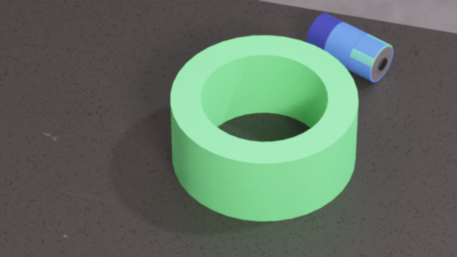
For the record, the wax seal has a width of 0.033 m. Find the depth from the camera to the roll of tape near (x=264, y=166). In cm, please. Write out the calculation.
Actual size ≈ 10.9 cm
Edge pixels: (171, 128), (356, 128)
Size in pixels = 356 − 171 = 185 px
Focal length ≈ 2240 px
Depth = focal length × actual size / size in pixels = 2240 × 10.9 / 185 = 132.0 cm
